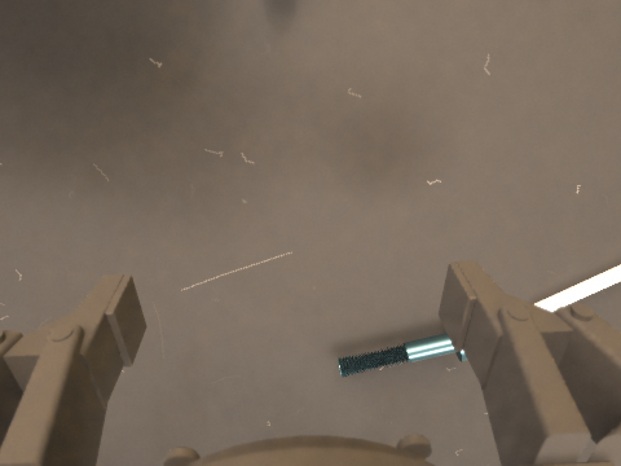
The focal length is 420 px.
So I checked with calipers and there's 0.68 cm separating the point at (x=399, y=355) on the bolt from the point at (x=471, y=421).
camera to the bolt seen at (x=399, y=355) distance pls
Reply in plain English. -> Estimated at 20.3 cm.
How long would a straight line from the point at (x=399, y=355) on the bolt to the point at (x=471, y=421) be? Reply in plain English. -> It looks closer to 9.1 cm, so I'd double-check that 0.68 cm.
